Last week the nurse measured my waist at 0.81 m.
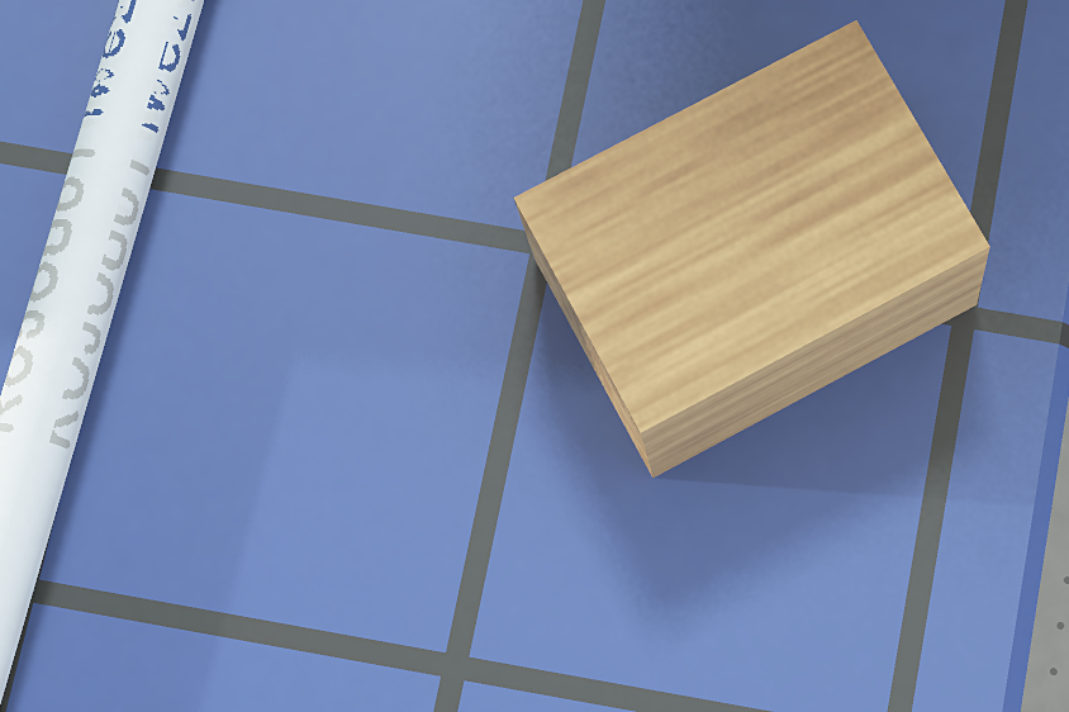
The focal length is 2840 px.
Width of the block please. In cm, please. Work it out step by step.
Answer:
Depth: about 28.5 cm
Edge pixels: (579, 339), (933, 150)
Size in the image = sqrt((933 - 579)^2 + (339 - 150)^2) = 401 px
Actual size = depth * size in the image / focal length = 28.5 * 401 / 2840 = 4.0 cm
